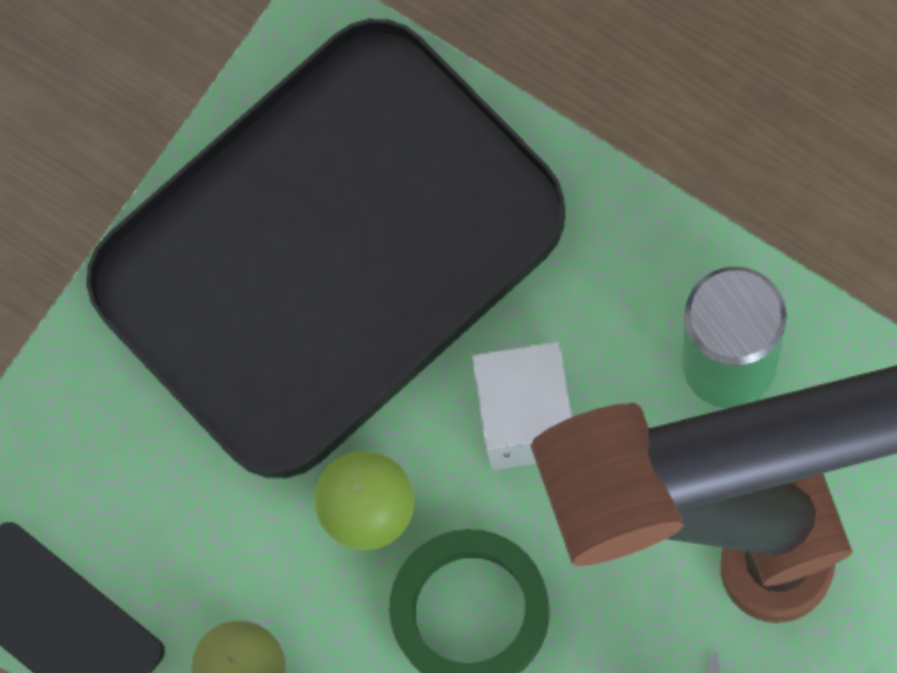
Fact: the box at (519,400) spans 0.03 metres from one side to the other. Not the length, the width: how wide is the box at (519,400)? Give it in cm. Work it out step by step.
Physical span = 3.0 cm (your figure)
There's nothing to calculate: the width is 3.0 cm.
